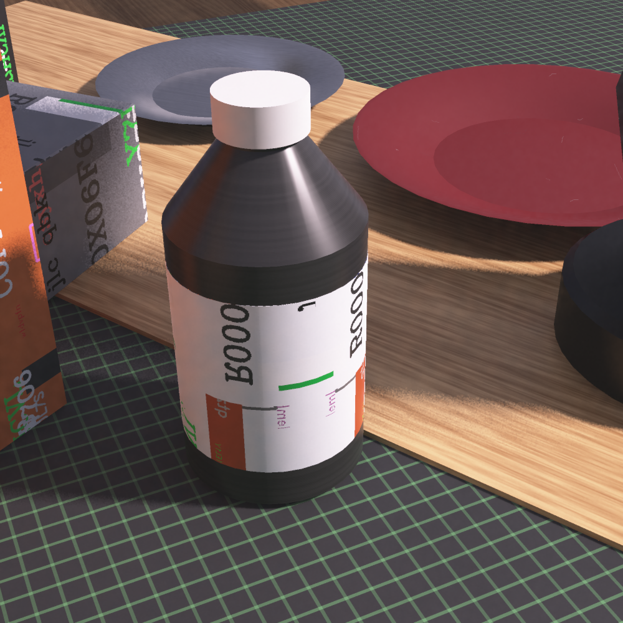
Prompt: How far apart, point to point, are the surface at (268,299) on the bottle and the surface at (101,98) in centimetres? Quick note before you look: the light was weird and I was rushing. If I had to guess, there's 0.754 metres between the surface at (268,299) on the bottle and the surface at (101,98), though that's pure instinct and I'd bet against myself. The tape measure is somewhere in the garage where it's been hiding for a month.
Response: 23.1

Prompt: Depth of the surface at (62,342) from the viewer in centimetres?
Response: 43.5

